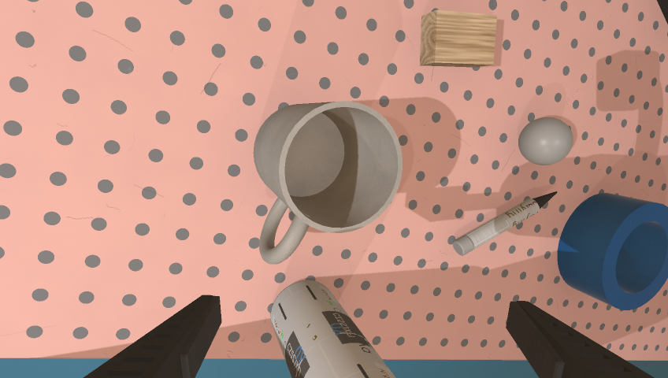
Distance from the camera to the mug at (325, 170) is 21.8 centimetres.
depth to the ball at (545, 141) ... 24.1 centimetres
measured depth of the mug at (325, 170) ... 21.8 centimetres
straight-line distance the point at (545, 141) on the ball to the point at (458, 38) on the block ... 8.8 centimetres
